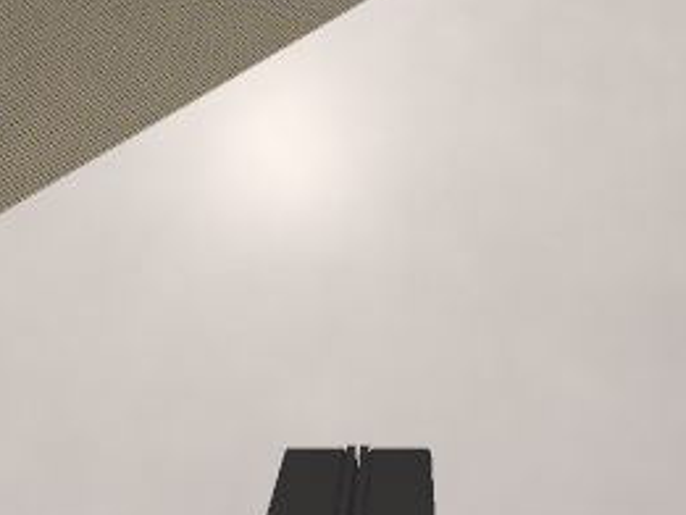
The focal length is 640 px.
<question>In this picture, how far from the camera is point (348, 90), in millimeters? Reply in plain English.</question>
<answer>Along the camera's viewing axis, point (348, 90) is 225mm out.</answer>
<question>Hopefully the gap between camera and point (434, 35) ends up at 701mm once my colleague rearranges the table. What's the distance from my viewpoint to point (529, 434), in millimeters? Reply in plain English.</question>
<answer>The camera is separated from point (529, 434) by 186mm.</answer>
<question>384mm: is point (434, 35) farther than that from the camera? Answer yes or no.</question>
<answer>no</answer>
